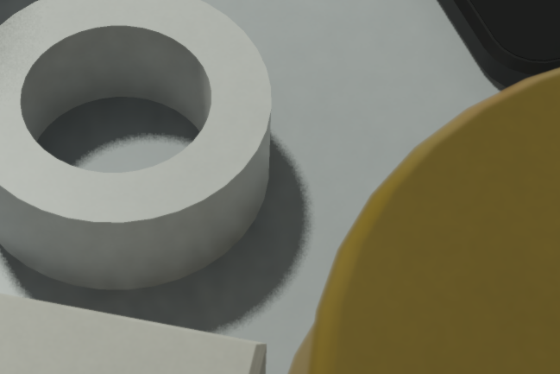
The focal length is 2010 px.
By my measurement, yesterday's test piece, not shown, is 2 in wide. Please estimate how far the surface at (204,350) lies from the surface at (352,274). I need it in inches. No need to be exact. 4 in
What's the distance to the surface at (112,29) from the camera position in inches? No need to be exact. 14 in
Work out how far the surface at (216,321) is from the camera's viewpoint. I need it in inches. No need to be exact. 13 in
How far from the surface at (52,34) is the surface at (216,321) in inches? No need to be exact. 2 in
